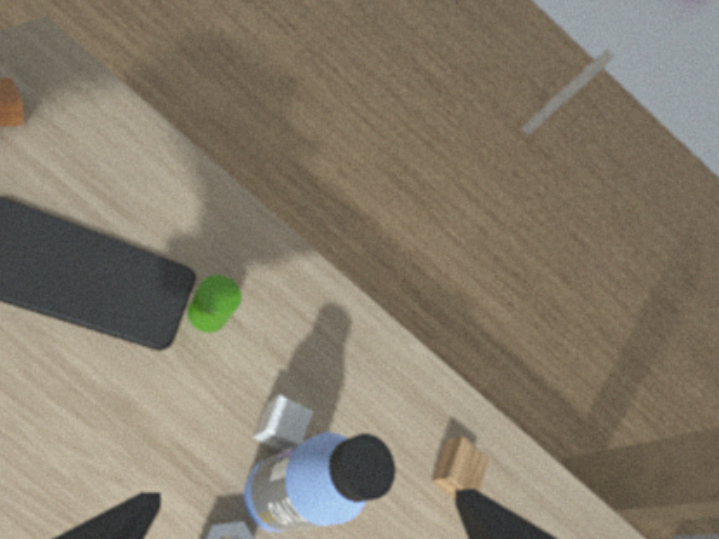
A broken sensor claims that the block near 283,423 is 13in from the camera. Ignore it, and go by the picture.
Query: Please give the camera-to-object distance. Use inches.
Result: 12
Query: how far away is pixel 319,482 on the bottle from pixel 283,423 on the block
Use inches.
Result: 3
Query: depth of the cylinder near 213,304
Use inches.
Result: 12
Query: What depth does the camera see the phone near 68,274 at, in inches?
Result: 12
